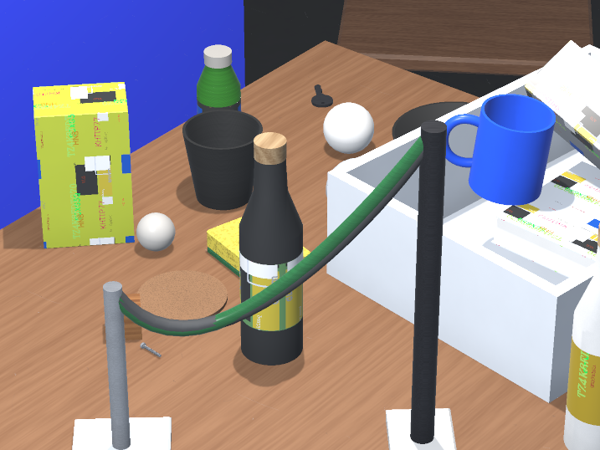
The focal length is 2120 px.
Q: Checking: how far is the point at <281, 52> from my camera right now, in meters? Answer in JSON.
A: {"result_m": 4.58}
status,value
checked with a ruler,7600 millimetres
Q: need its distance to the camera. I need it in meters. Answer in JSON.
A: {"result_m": 7.6}
